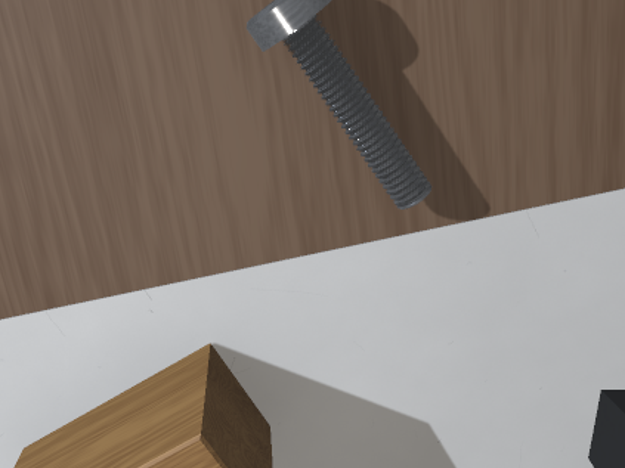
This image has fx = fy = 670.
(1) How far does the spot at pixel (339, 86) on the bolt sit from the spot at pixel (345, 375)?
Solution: 13 centimetres.
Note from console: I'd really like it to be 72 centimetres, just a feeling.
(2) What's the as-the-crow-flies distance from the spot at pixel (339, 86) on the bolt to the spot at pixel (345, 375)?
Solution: 13 centimetres.
